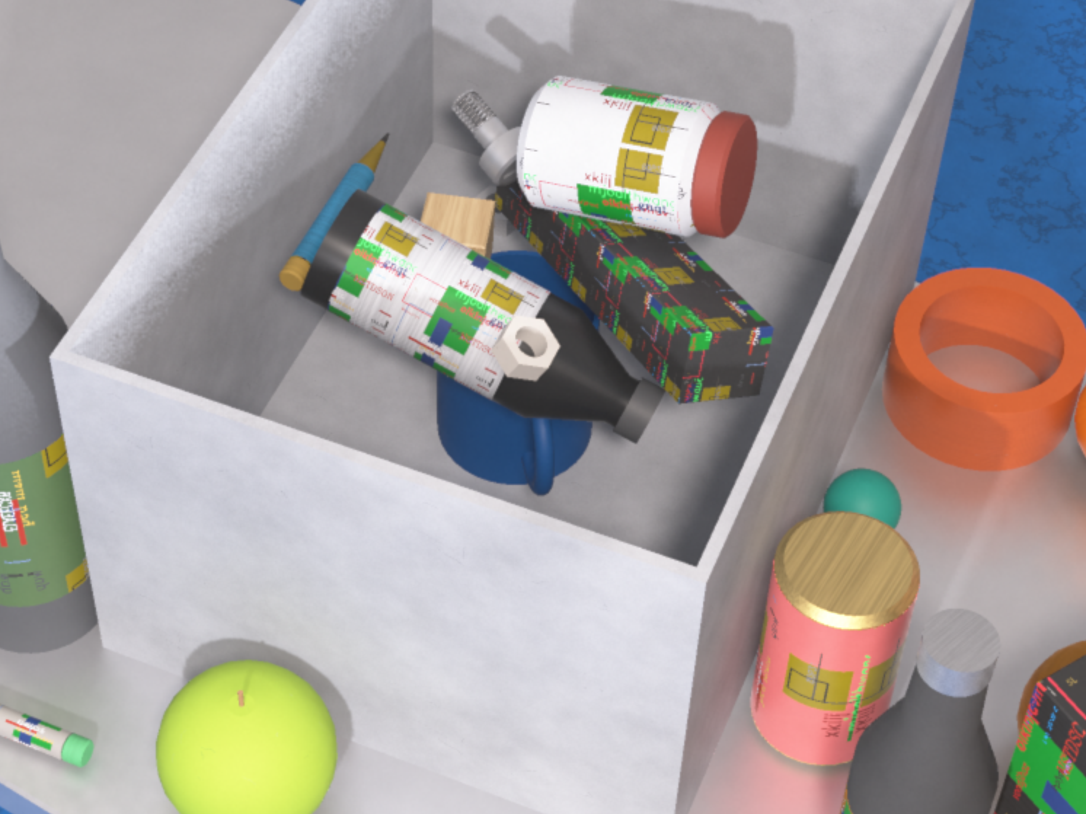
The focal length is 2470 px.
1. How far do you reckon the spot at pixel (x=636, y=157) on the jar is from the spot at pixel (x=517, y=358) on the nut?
Around 12 cm.
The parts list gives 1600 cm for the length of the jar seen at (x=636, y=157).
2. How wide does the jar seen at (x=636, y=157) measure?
6.5 cm or so.
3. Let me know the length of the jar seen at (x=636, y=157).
That 1600 cm doesn't fit this picture. I'd estimate 11.6 cm.
